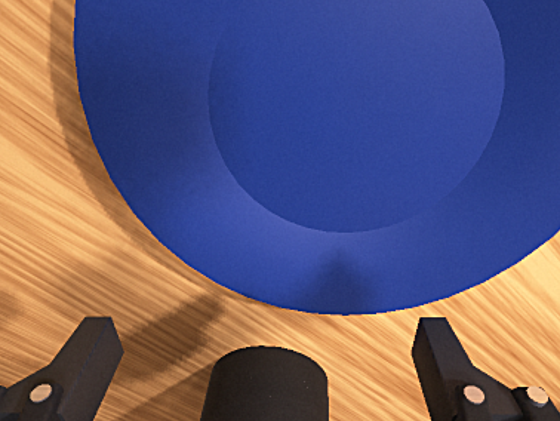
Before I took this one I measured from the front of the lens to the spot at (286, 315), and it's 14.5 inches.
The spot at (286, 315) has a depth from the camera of 14.5 inches.
